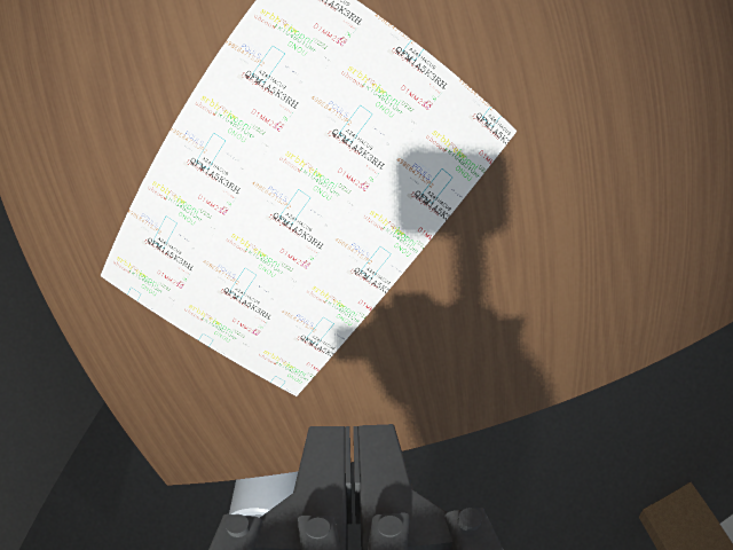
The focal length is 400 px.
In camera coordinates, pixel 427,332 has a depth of 34 centimeters.
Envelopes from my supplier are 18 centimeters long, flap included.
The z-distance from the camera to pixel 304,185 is 28 centimeters.
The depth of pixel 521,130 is 28 centimeters.
